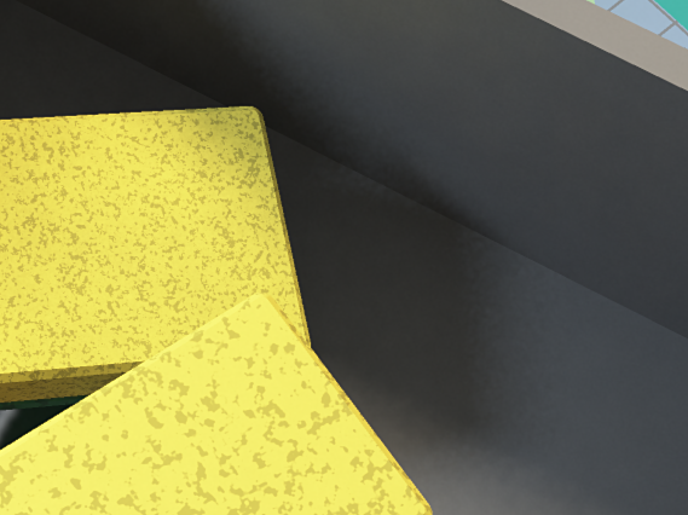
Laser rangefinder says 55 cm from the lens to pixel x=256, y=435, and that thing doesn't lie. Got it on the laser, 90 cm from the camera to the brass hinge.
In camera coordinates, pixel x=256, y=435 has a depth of 55 cm.
